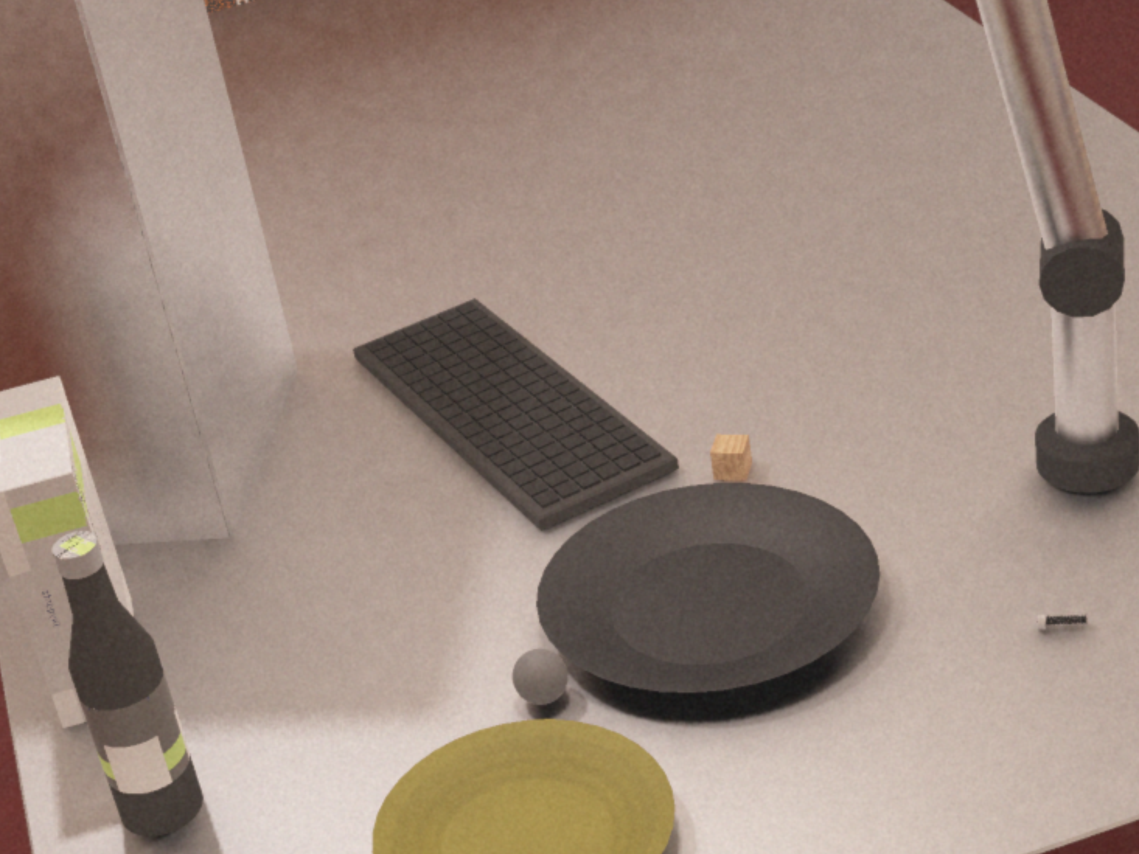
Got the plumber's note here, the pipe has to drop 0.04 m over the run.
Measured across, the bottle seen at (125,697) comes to 0.06 m.
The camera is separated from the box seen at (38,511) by 1.56 m.
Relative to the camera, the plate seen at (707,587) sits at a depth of 1.64 m.
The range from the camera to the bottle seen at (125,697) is 1.47 m.
